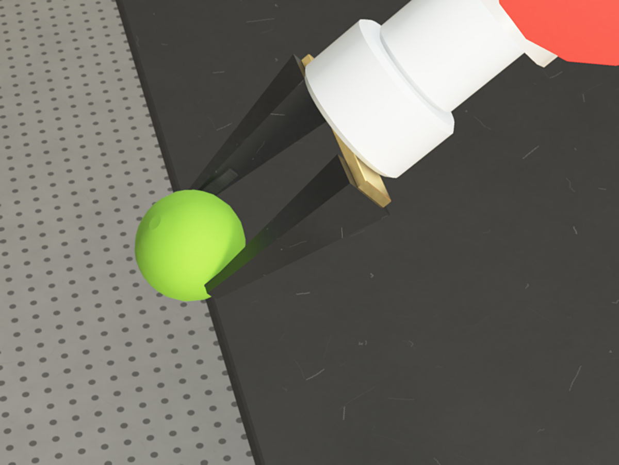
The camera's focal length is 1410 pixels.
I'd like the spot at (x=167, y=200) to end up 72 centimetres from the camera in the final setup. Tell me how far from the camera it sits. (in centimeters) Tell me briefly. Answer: That's 75 centimetres.
